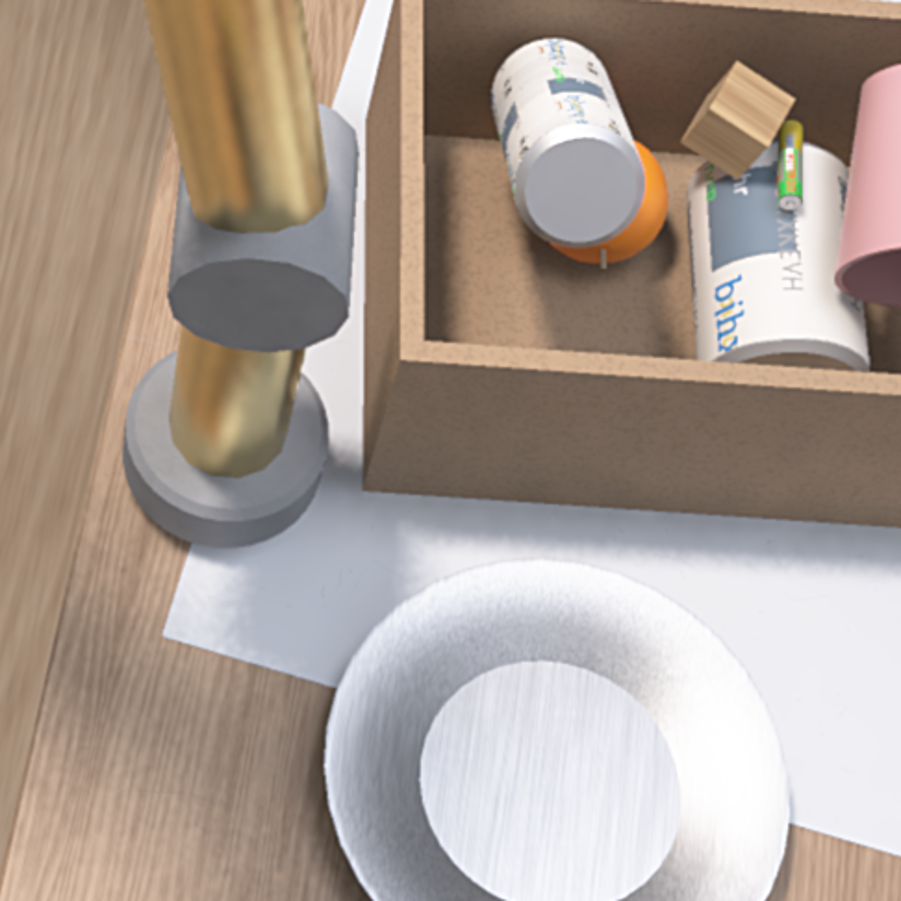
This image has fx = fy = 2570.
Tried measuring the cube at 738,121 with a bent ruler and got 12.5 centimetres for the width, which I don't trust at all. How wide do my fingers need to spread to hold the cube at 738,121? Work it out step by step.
Depth: about 111.8 cm
Endpoints: (707, 100), (770, 142)
Size in pixels = sqrt((770 - 707)^2 + (142 - 100)^2) = 76 px
Actual size = depth * size in pixels / focal length = 111.8 * 76 / 2570 = 3.3 cm
